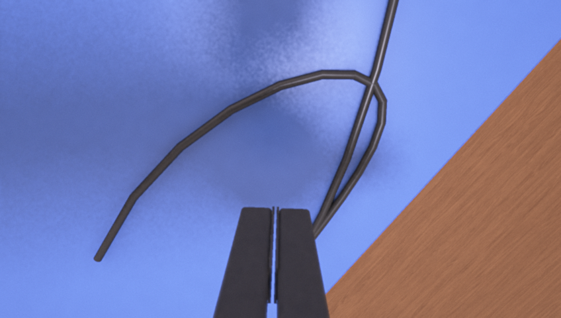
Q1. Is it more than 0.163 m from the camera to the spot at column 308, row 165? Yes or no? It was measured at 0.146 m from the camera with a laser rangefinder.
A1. No

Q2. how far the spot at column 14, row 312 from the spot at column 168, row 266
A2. 0.079 m

